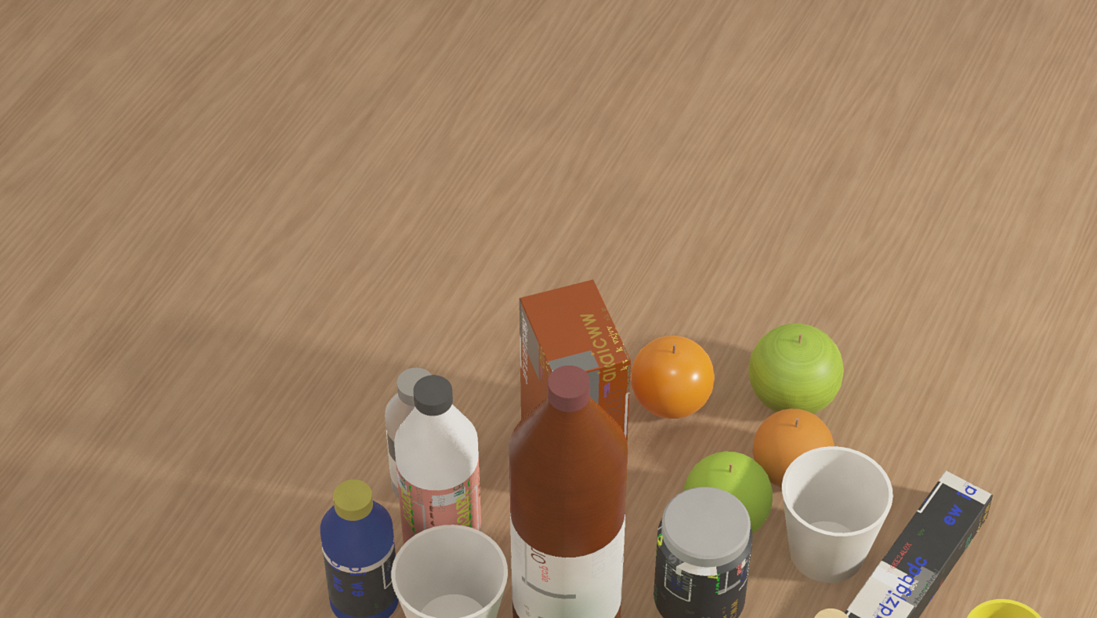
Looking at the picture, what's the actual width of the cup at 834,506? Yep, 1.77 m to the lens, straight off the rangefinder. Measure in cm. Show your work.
Depth = 177.0 cm (given)
Endpoints: (782, 488), (876, 535)
Apparent size = √((876 − 782)² + (535 − 488)²) = 105 px
Focal length ≈ 2190 px
True size = depth × apparent size / focal length = 177.0 × 105 / 2190 = 8.5 cm
